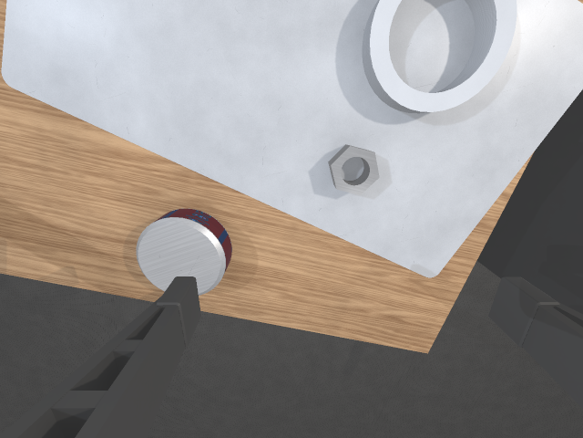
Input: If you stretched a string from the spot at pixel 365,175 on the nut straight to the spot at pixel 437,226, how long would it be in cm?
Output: 9.9 centimeters.
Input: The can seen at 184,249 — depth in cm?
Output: 23.9 centimeters.
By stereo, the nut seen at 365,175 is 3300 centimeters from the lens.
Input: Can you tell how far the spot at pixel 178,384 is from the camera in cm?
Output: 128.6 centimeters.
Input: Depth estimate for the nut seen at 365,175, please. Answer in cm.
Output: That 3300 centimeters doesn't fit this picture. I'd estimate 23.4 centimeters.
